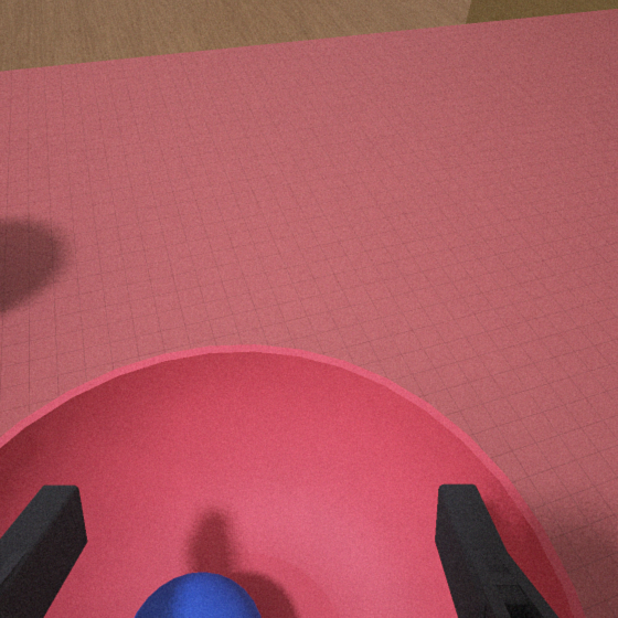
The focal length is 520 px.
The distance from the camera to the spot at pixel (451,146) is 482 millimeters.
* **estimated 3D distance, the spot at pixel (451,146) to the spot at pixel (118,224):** 302 millimeters
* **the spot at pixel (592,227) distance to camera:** 415 millimeters
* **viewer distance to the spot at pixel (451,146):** 482 millimeters
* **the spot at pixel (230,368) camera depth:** 240 millimeters
